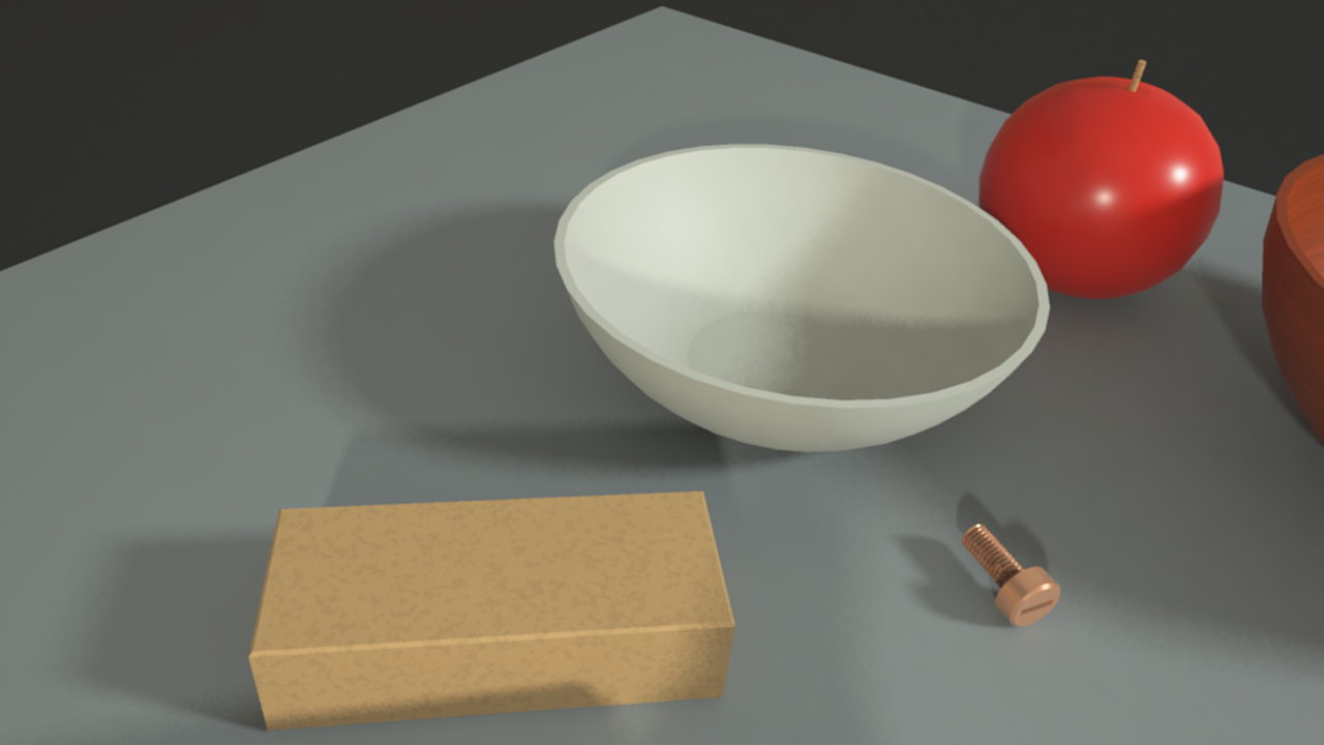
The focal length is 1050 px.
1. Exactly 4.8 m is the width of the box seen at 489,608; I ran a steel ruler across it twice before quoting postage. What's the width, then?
Roughly 4.8 centimeters. The 4.8 m figure must have the wrong number or unit.
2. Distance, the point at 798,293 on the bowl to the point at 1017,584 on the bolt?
14.5 centimeters
